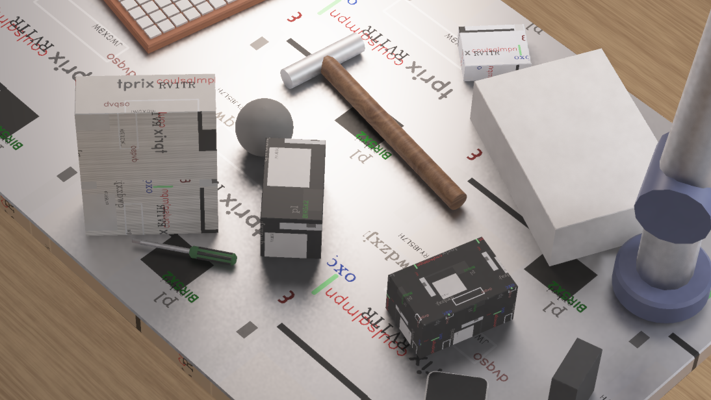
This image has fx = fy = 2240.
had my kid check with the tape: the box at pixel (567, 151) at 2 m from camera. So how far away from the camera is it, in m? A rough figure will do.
The z-distance from the camera to the box at pixel (567, 151) is 2 m.

